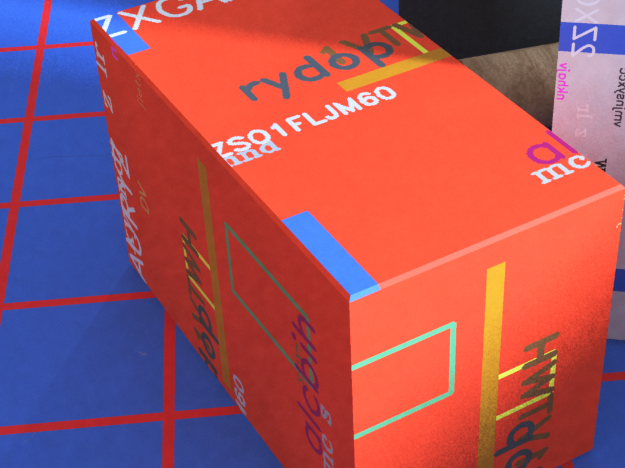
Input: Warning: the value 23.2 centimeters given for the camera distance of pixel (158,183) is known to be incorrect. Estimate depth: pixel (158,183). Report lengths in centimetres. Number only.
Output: 31.8
